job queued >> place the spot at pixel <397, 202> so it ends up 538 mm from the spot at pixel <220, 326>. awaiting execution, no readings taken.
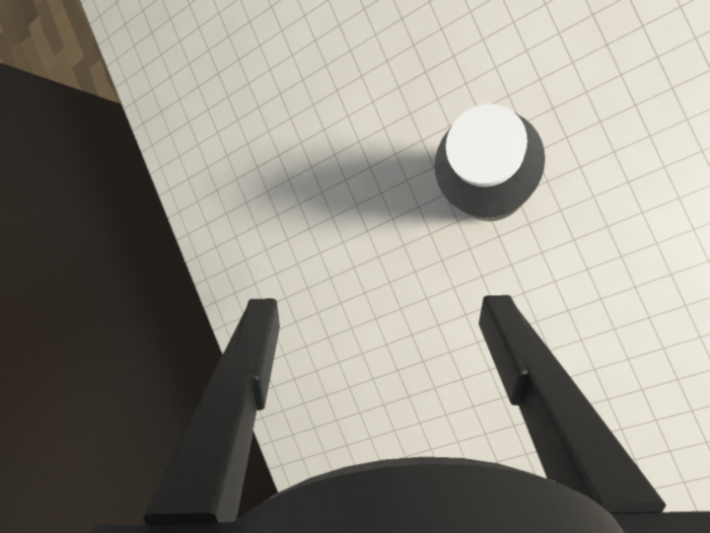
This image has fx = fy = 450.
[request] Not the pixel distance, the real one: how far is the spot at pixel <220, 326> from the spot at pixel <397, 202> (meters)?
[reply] Roughly 0.198 m.
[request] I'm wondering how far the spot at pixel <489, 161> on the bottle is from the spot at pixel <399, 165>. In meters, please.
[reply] Roughly 0.181 m.
